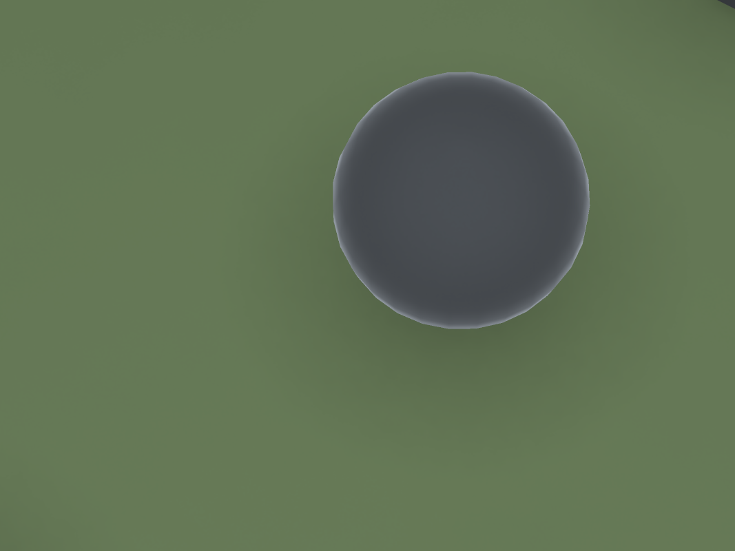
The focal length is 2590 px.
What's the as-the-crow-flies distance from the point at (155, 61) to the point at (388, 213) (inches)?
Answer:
4.5 inches.
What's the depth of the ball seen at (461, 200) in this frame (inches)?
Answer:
25.2 inches.
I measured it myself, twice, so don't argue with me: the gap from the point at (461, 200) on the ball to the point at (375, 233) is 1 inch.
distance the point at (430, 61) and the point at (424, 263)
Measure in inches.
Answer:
4.1 inches.
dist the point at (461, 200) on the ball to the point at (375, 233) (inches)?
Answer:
1 inch.
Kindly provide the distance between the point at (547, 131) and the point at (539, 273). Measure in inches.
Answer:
1.5 inches.
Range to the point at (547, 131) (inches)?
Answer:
26.6 inches.
